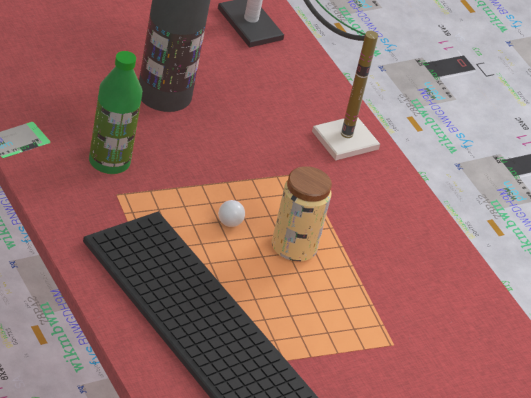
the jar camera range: 3.1 m.
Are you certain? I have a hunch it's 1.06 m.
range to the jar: 3.1 m.
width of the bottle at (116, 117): 0.06 m.
